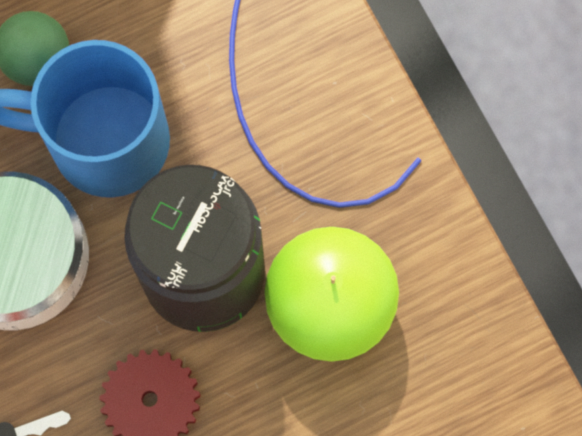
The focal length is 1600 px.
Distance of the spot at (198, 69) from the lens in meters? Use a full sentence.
The distance between the lens and the spot at (198, 69) is 0.938 meters.
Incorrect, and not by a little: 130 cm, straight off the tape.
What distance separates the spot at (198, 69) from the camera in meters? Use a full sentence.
The distance from the camera to the spot at (198, 69) is 1.3 meters.
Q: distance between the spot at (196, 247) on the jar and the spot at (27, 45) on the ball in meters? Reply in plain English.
Straight-line distance, the spot at (196, 247) on the jar to the spot at (27, 45) on the ball: 0.253 meters.
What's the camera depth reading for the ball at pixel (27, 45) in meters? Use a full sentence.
In camera coordinates, the ball at pixel (27, 45) has a depth of 1.244 meters.
